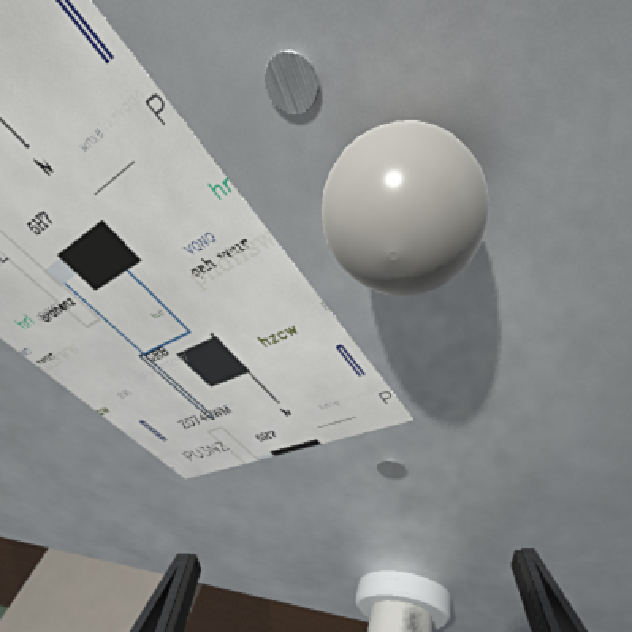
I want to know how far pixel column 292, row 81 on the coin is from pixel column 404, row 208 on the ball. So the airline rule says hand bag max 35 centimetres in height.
I get 7.2 centimetres.
